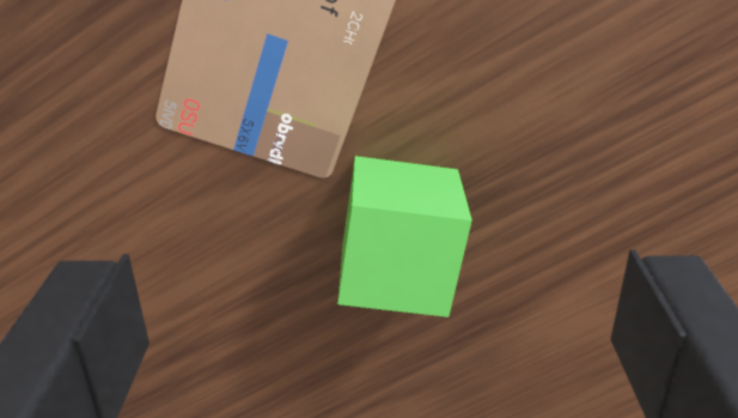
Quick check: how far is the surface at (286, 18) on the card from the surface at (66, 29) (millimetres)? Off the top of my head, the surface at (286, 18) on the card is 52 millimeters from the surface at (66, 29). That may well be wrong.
61

